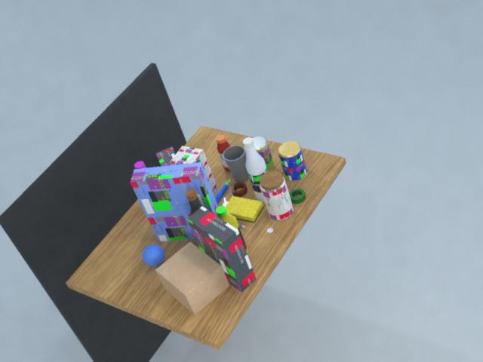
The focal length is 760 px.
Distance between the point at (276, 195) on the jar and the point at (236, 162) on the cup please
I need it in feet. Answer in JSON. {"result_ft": 0.8}
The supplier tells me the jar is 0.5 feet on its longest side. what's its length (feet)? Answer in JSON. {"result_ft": 0.5}
